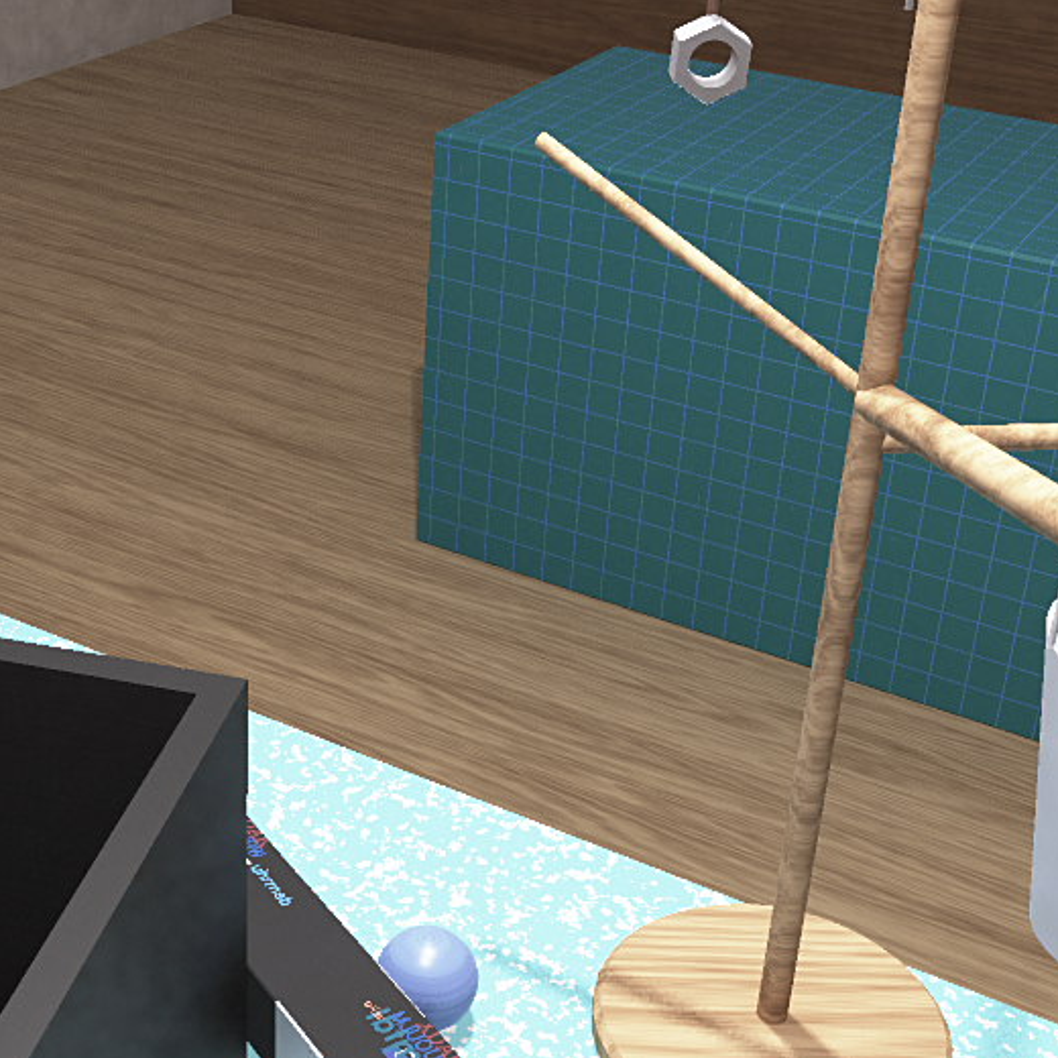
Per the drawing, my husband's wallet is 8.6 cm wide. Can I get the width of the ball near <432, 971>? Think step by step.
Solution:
Distance: about 73.6 cm
Opposite edges: (403, 933), (469, 1007)
Apparent span = sqrt((469 - 403)^2 + (1007 - 933)^2) = 99 px
Focal length: about 1960 px
Physical span = distance * apparent span / focal length = 73.6 * 99 / 1960 = 3.7 cm
